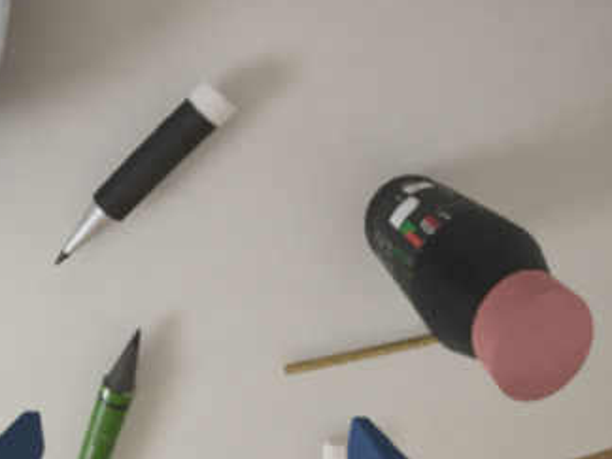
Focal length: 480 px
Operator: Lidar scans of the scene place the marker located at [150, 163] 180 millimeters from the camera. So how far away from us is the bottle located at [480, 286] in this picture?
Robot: 119 millimeters
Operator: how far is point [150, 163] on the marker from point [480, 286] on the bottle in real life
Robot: 127 millimeters
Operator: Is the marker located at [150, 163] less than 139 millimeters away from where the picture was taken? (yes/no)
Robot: No
